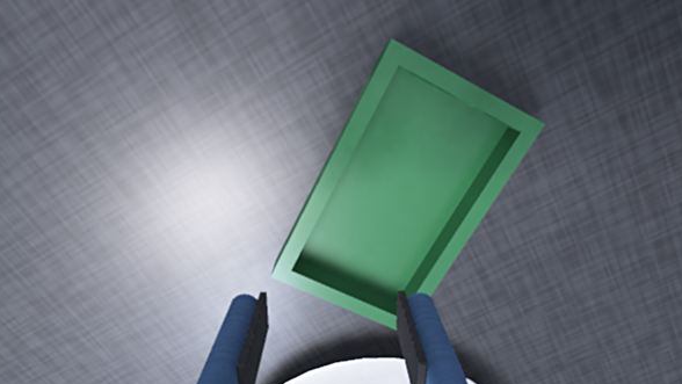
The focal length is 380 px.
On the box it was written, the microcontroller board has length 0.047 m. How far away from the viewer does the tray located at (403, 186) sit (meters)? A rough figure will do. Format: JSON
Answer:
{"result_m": 0.19}
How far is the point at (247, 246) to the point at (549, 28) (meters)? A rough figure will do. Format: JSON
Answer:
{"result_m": 0.18}
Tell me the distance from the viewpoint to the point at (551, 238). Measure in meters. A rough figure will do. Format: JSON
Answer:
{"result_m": 0.21}
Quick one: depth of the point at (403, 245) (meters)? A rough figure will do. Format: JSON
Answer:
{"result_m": 0.2}
